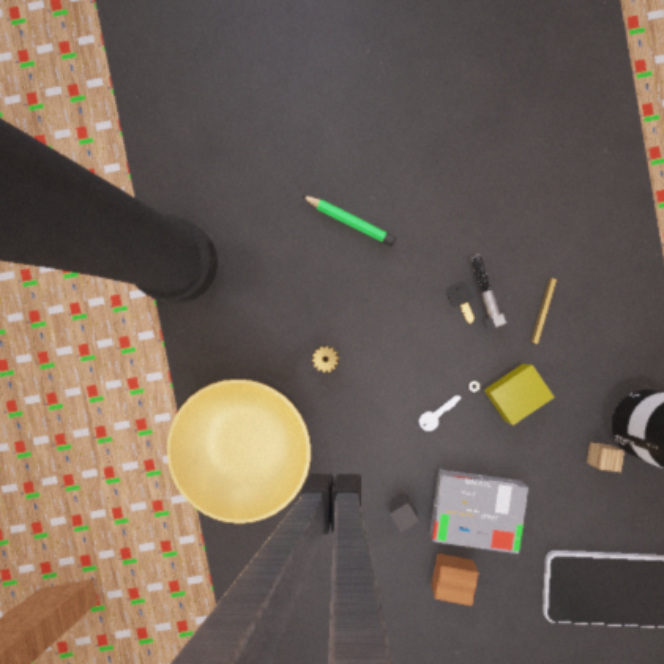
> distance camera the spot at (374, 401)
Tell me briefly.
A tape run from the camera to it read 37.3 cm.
Using the given value, 37.3 cm.
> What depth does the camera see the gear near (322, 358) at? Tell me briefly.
36.9 cm.
